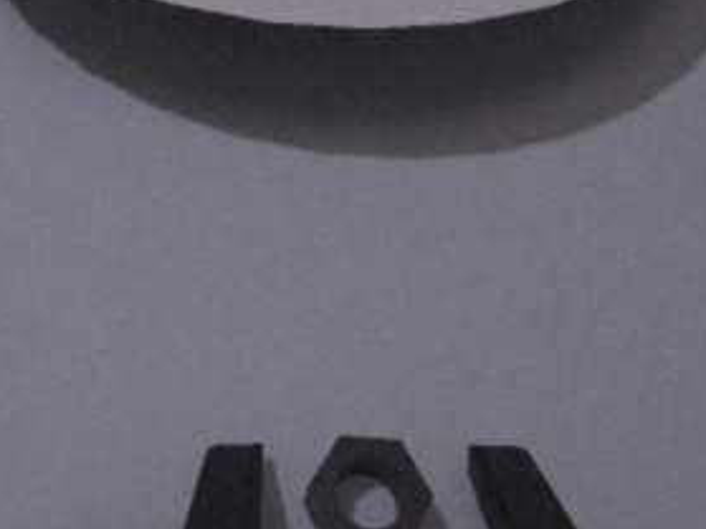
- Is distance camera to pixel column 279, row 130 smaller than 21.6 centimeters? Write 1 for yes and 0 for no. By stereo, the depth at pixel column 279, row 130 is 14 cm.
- 1
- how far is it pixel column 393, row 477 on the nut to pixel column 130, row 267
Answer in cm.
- 4.5 centimeters
